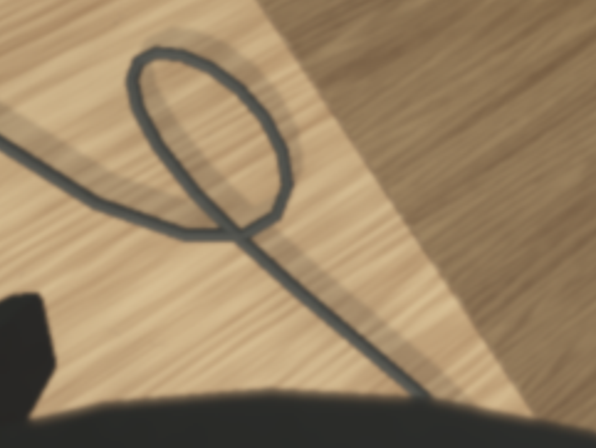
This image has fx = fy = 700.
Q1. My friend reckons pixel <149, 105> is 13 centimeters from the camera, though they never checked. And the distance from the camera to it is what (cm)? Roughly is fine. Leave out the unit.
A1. 21

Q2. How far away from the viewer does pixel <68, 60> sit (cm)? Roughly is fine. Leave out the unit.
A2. 21

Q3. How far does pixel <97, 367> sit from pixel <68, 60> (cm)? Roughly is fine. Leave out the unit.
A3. 9

